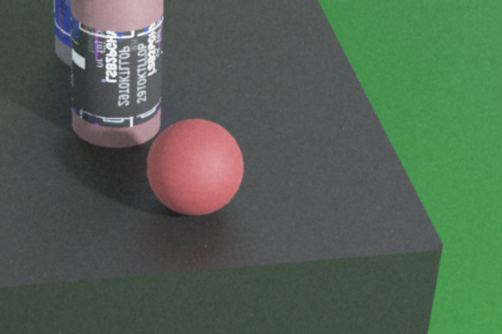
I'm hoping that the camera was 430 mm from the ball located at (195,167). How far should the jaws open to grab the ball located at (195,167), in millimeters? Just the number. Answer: 55
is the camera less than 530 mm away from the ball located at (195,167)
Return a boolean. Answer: false
